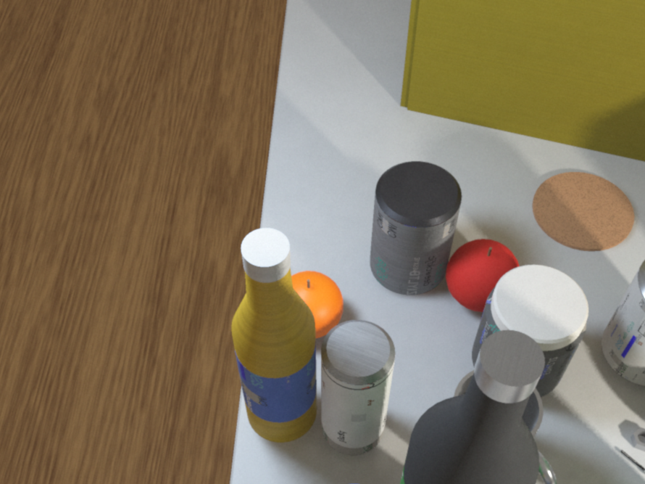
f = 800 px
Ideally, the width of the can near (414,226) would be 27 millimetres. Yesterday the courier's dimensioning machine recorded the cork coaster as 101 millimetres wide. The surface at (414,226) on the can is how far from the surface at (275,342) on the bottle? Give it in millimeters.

184

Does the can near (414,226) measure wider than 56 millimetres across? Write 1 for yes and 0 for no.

1

